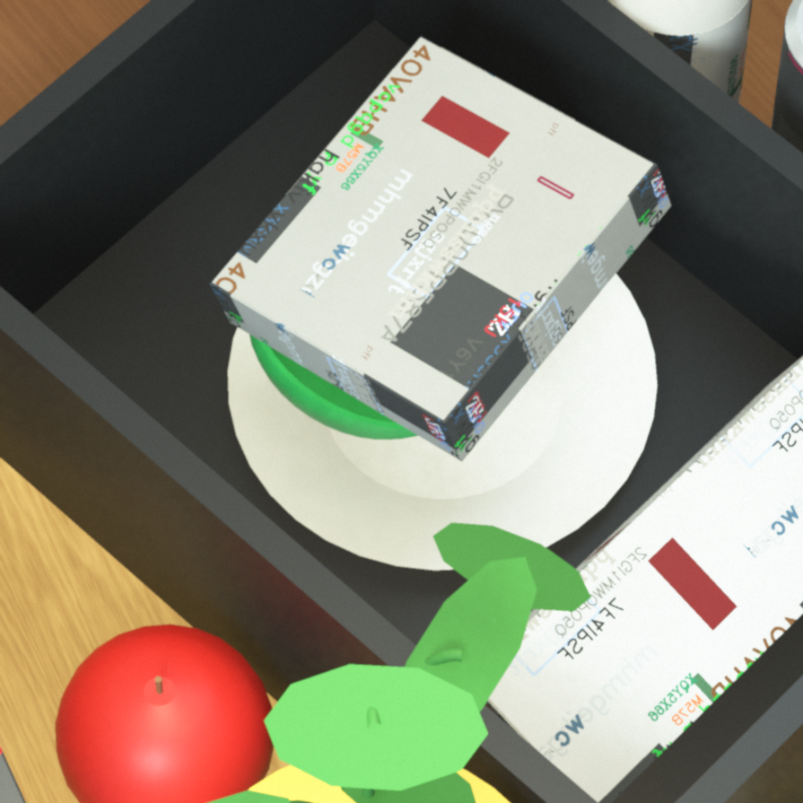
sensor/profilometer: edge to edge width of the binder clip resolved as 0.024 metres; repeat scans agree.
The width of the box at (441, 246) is 0.12 metres.
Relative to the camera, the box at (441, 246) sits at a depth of 1.58 metres.
